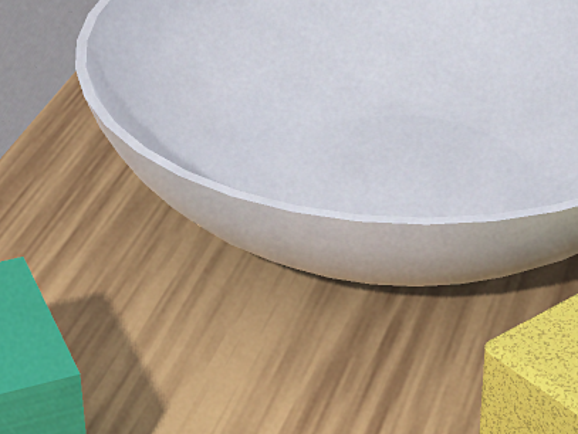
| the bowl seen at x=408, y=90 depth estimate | 568 mm |
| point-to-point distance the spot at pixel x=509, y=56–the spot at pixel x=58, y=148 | 148 mm |
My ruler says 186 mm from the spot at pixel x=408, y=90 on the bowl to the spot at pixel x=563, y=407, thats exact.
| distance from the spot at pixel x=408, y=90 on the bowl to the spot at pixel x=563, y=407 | 186 mm |
